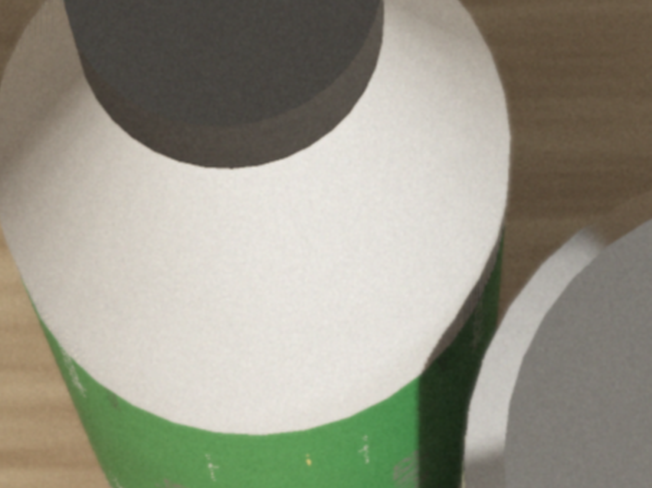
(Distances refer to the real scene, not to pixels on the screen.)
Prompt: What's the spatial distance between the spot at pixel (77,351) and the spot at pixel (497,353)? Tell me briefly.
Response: About 4.7 cm, straight-line.

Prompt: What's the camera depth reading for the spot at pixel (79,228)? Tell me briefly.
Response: Maybe 34.4 cm.

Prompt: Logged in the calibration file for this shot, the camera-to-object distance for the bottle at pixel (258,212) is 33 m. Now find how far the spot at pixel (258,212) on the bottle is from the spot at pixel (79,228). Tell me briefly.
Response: ~2.3 cm

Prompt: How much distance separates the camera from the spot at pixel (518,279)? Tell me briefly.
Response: About 47.8 cm from the camera.

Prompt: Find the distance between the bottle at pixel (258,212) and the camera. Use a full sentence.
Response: Roughly 33.2 cm. The 33 m figure must have the wrong number or unit.

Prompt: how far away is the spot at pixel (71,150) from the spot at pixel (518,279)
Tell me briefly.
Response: I'd say 14.9 cm.

